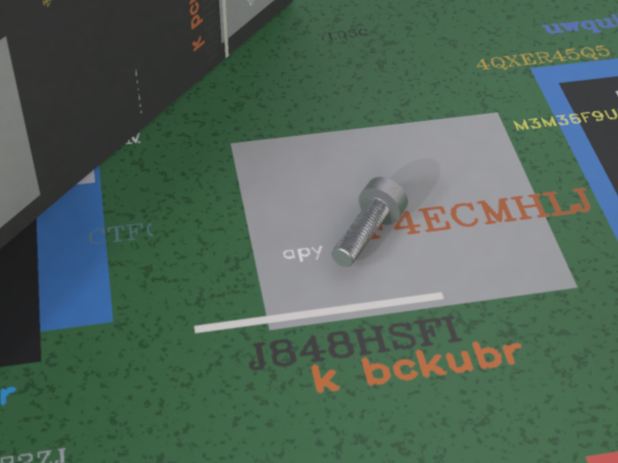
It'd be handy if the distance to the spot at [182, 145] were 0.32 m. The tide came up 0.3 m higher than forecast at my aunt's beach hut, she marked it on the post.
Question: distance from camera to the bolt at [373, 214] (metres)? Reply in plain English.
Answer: The distance from the camera to the bolt at [373, 214] is 0.243 m.

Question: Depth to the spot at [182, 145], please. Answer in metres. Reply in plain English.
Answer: The spot at [182, 145] is at a depth of 0.268 m.

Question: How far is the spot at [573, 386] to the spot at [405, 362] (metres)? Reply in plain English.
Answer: As the crow flies, the spot at [573, 386] to the spot at [405, 362] is 0.031 m.

